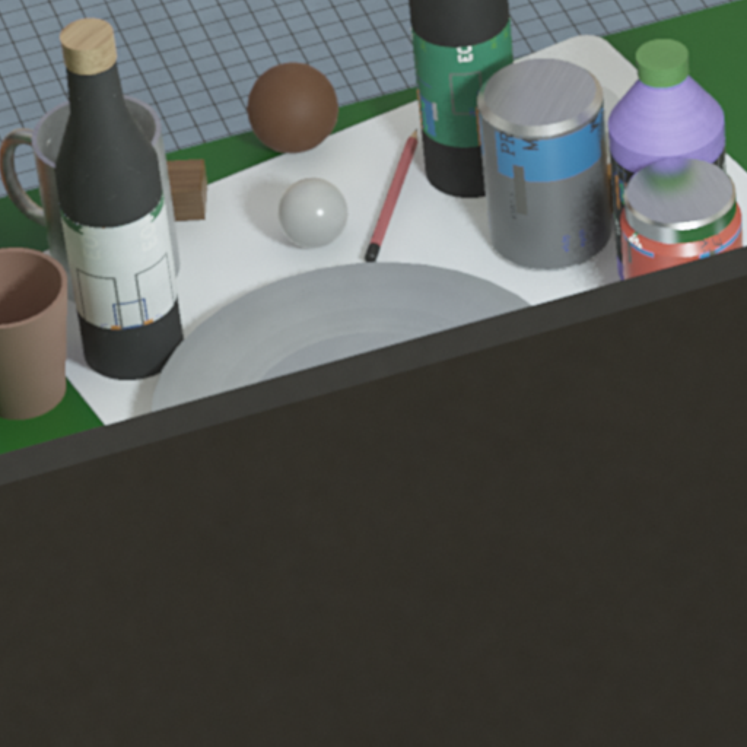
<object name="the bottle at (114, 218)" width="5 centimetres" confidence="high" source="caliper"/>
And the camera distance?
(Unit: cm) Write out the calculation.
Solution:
Real size = 5.0 cm (given)
Opposite edges: (61, 207), (162, 192)
Size in pixels = √((162 − 61)² + (207 − 192)²) = 102 px
Focal length ≈ 4530 px
Distance from the camera = focal length × real size ÷ size in pixels = 4530 × 5.0 ÷ 102 = 222.1 cm
